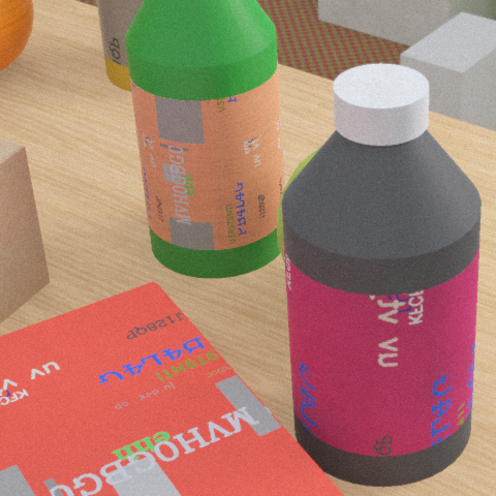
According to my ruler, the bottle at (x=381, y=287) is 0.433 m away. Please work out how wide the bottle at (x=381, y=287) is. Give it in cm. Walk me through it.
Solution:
Depth ≈ 43.3 cm (from the question)
Edges: (285, 275), (477, 275)
Size in pixels = 477 - 285 = 192 px
Focal length ≈ 1300 px
Physical size = depth × size in pixels / focal length = 43.3 × 192 / 1300 = 6.4 cm
